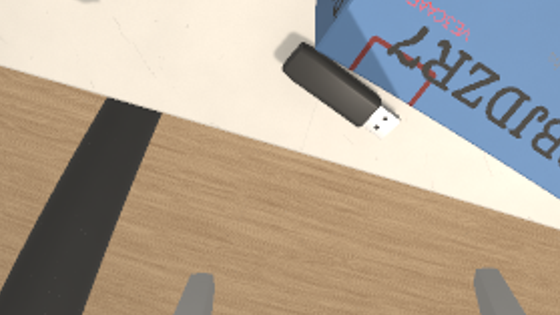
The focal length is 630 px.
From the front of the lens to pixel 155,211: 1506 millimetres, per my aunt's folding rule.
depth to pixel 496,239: 1501 millimetres
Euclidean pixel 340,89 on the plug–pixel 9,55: 149 millimetres
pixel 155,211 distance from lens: 1506 millimetres
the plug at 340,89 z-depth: 259 millimetres
